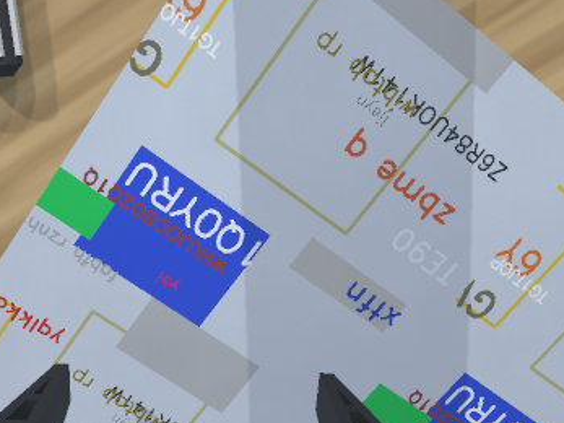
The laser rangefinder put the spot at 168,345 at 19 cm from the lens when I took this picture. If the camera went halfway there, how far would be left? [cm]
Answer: Going by the figure you gave, it's 9.5 cm.
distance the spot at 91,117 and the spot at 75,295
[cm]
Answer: 5.4 cm
